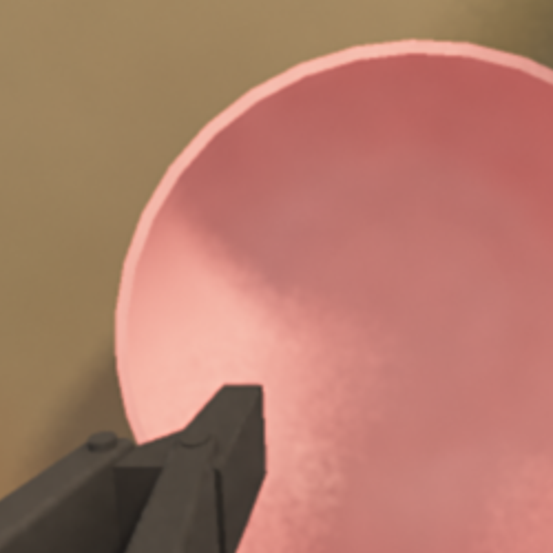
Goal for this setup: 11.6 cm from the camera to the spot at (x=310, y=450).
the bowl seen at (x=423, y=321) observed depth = 23.2 cm
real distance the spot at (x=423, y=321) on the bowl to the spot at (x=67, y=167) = 12.7 cm
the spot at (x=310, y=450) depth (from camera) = 23.7 cm
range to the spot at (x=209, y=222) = 21.3 cm
